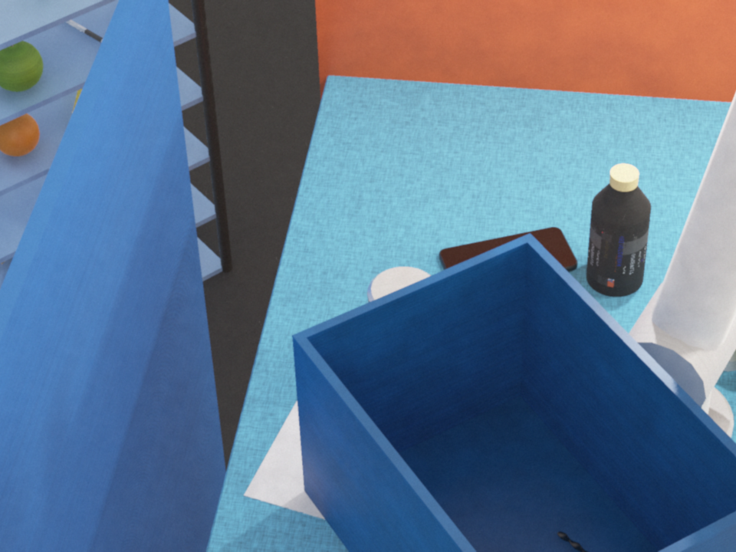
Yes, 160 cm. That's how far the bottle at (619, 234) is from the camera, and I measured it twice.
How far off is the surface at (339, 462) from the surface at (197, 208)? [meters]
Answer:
1.32m
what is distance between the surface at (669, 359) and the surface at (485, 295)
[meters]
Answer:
0.16m
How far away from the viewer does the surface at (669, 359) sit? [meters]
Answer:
1.4m
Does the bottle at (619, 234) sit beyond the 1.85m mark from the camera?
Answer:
no
